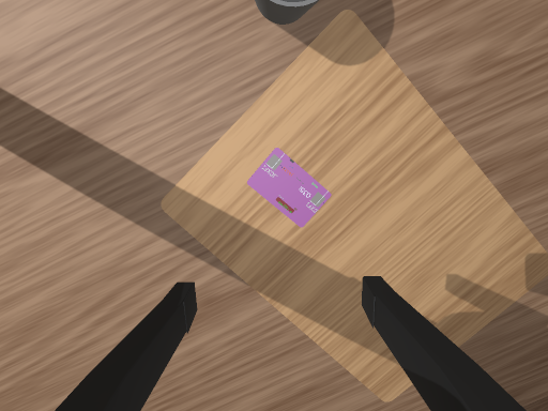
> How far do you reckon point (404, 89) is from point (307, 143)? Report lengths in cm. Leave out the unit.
12
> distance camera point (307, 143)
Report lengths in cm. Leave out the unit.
36
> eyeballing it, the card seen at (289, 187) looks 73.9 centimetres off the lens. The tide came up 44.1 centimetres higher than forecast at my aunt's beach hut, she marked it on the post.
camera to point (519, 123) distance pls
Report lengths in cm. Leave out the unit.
37.2
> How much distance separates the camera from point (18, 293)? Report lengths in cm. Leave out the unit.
38.7
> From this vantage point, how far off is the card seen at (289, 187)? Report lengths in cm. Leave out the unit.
37
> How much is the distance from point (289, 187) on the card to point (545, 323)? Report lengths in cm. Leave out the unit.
40.8
